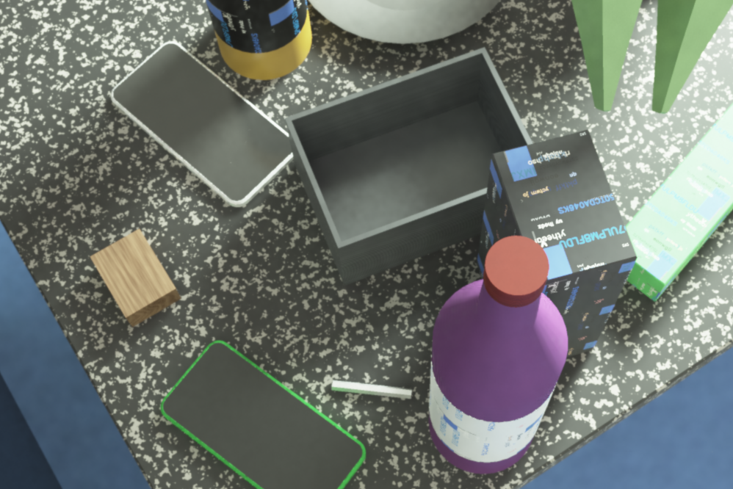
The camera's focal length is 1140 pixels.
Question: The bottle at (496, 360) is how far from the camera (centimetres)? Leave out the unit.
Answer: 60

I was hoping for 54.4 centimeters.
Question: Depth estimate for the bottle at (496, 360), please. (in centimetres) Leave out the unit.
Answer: 60

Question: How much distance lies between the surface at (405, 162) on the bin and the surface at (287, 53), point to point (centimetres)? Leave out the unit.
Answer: 12.7

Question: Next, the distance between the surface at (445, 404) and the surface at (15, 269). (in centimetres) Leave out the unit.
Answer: 134.7

